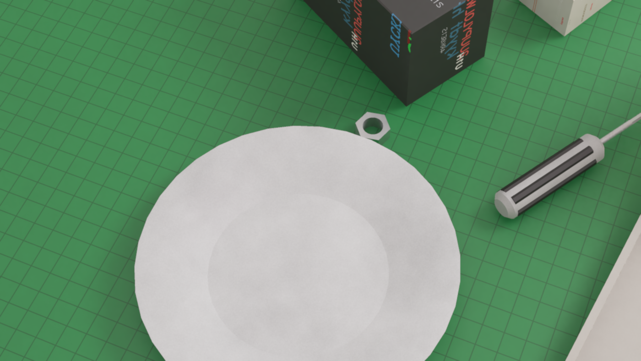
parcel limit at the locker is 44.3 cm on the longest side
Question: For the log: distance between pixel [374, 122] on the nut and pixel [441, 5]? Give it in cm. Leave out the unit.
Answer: 8.8

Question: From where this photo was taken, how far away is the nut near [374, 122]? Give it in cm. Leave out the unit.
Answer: 70.4

